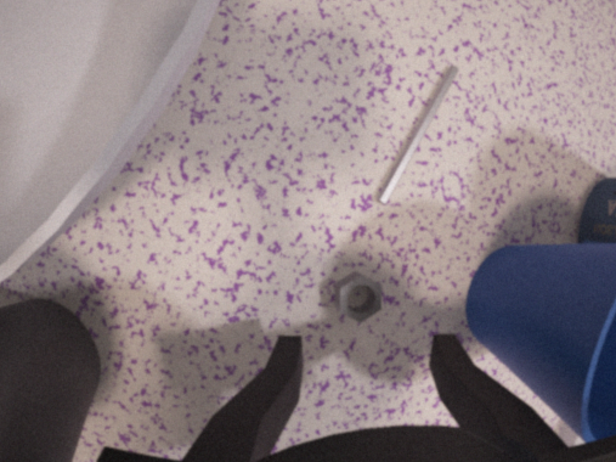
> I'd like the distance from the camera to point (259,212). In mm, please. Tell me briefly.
About 134 mm.
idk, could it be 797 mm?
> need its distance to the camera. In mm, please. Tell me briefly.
About 134 mm.
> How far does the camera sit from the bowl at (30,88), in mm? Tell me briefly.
109 mm, roughly.
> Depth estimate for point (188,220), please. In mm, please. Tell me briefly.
It's roughly 129 mm from the lens.
